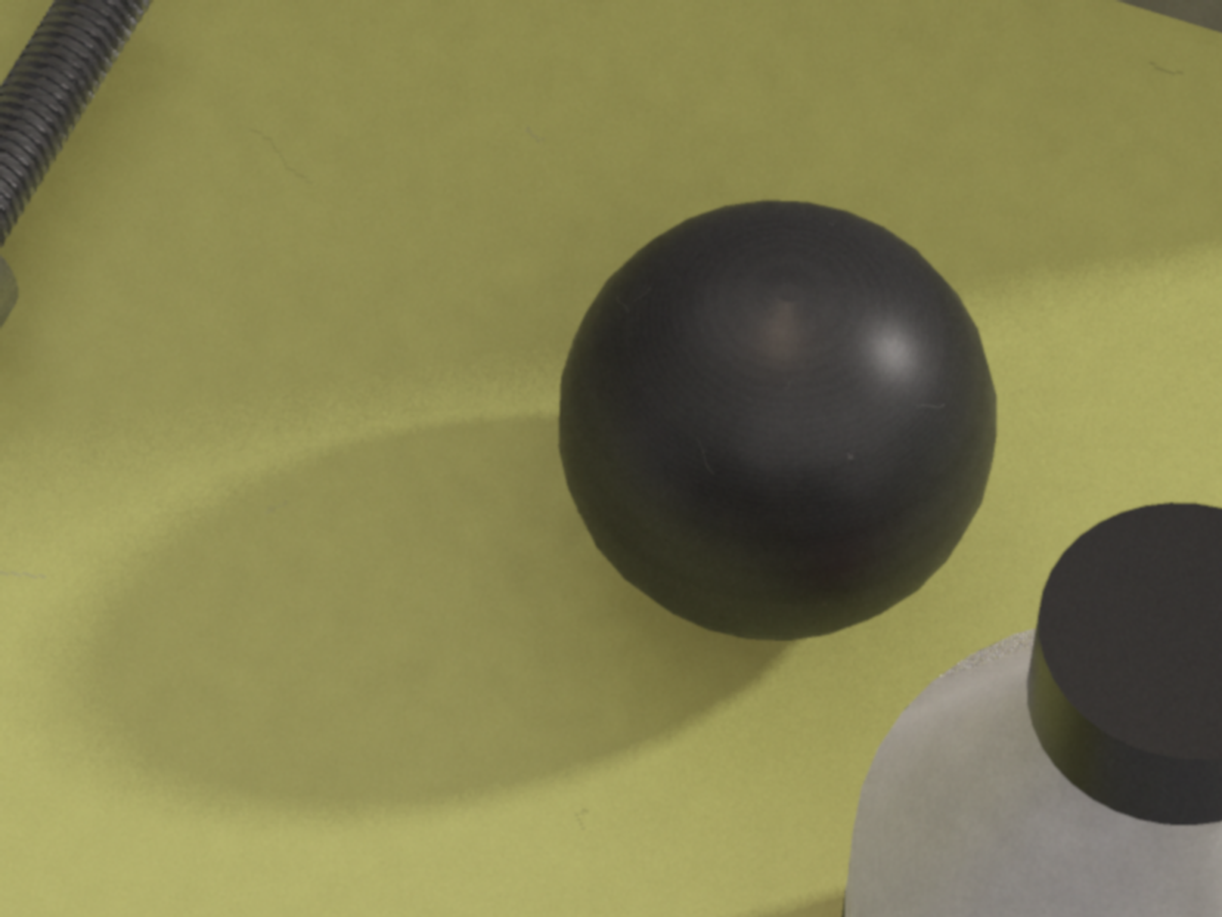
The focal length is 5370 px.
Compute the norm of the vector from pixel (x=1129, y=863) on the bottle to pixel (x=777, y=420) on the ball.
5.4 in

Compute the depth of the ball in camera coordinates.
26.2 in

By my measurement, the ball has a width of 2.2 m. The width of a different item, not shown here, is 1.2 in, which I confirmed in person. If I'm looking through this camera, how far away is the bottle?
21.3 in

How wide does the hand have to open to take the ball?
About 2.2 in, going by the photo. Is 2.2 m a typo?

